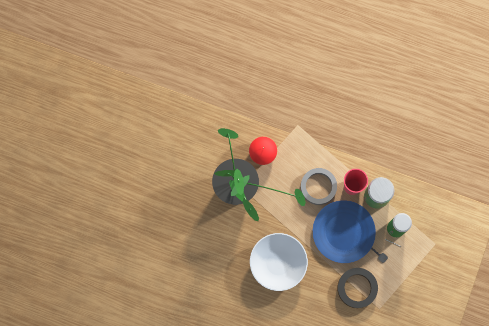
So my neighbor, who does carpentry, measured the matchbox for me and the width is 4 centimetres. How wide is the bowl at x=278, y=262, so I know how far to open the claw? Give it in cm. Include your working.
Distance from the camera ≈ 317.7 cm
Edges: (250, 262), (307, 262)
Size in the image = 307 - 250 = 57 px
Focal length ≈ 1120 px
Actual size = distance from the camera * size in the image / focal length = 317.7 * 57 / 1120 = 16.2 cm
